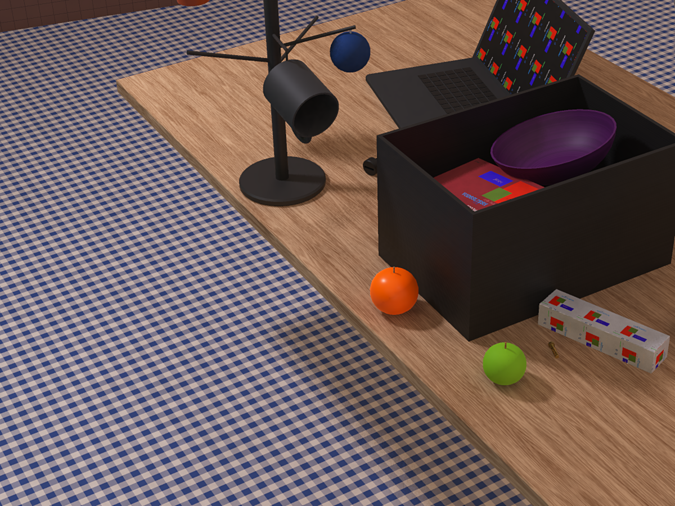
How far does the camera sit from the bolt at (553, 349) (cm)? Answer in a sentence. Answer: The range from the camera to the bolt at (553, 349) is 181 cm.
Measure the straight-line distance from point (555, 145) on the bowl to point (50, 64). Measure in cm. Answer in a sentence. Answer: Measured in 3D, the distance from point (555, 145) on the bowl to point (50, 64) is 286 cm.
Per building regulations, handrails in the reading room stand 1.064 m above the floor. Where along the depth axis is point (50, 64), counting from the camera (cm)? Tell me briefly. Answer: The distance between the lens and point (50, 64) is 447 cm.
